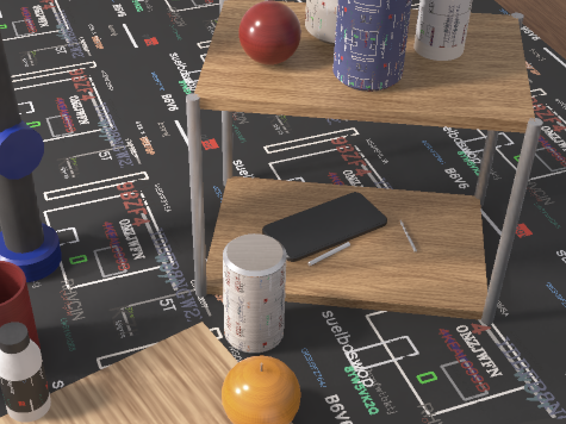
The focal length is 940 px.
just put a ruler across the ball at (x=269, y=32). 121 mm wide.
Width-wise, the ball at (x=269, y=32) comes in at 121 mm.
